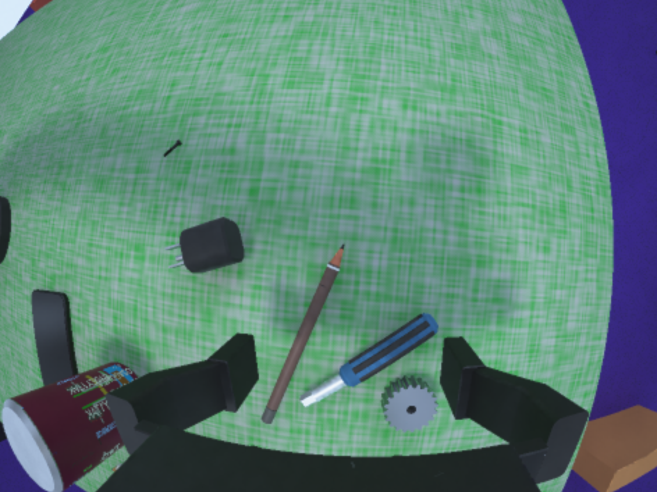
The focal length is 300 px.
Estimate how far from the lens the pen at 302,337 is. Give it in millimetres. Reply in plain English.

Maybe 192 millimeters.

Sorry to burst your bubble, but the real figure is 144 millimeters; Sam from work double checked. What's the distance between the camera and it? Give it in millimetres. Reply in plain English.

Depth: 144 millimeters.

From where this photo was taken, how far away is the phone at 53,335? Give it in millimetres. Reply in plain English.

156 millimeters.

